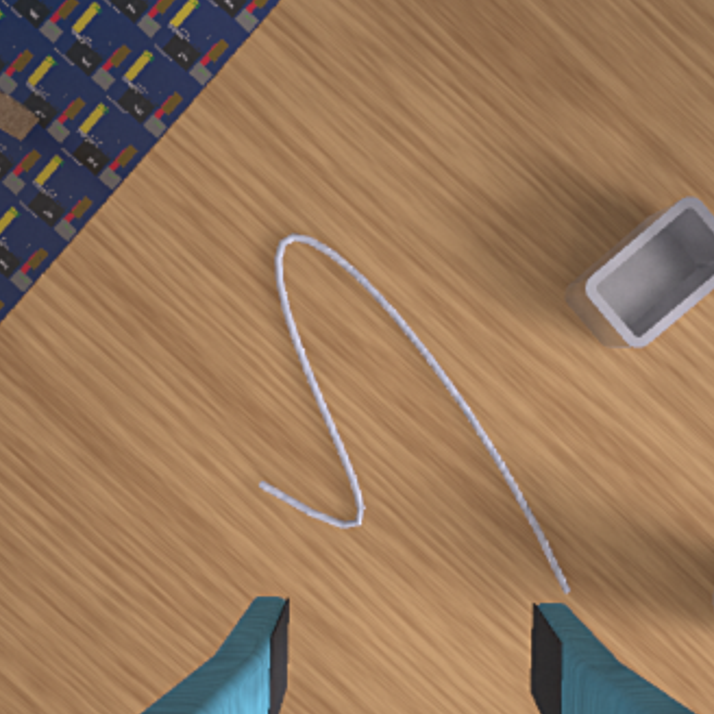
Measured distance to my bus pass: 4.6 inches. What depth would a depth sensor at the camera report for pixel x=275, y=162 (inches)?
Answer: That's 14.7 inches.
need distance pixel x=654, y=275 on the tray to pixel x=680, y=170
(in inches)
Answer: Roughly 3.1 inches in a straight line.
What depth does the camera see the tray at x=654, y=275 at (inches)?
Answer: I'd say 13.9 inches.
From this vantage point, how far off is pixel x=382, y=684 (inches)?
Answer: Approximately 14.6 inches.
